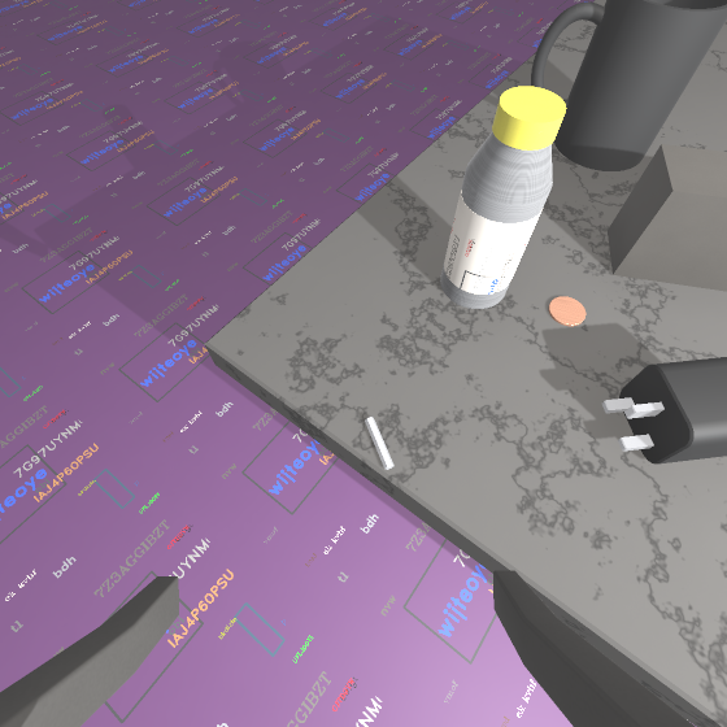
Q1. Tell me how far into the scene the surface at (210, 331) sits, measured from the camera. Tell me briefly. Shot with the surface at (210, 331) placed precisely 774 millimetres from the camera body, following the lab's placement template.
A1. From what you told me, 774 millimetres.

